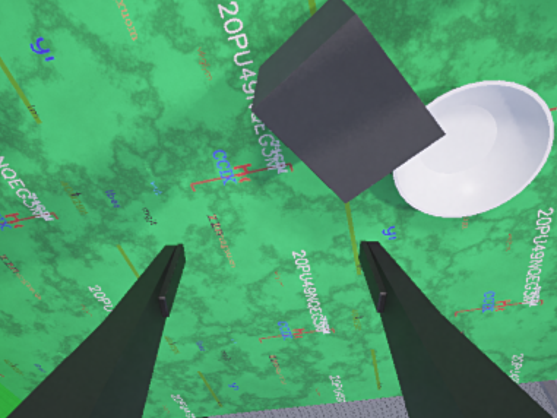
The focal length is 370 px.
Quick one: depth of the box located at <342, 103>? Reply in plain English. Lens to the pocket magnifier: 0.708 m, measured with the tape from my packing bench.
Close to 0.218 m.
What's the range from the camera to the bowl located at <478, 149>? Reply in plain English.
It's about 0.338 m away.
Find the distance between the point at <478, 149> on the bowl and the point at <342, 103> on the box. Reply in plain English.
Close to 0.188 m.
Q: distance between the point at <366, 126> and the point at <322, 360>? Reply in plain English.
About 0.415 m.
